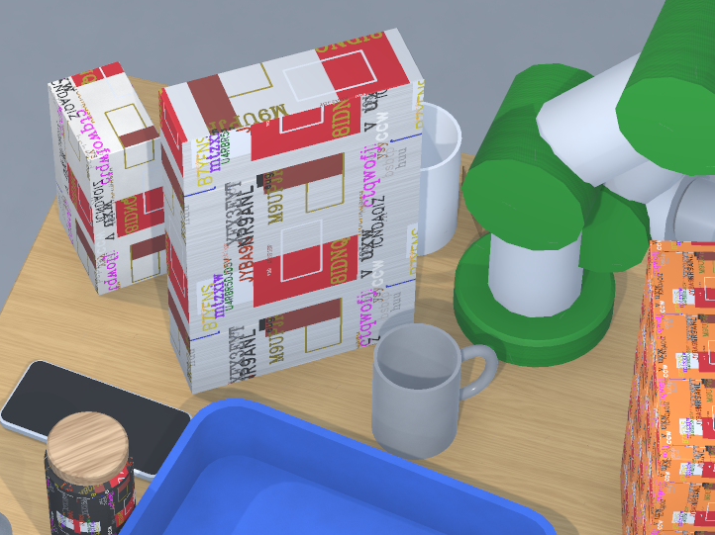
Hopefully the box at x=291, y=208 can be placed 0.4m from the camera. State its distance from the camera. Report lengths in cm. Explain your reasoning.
Real size: about 20.8 cm
Opposite edges: (165, 244), (419, 179)
Size in the image = sqrt((419 - 165)^2 + (244 - 179)^2) = 262 px
Focal length: about 3270 px
Distance = focal length * real size / size in the image = 3270 * 20.8 / 262 = 259.6 cm
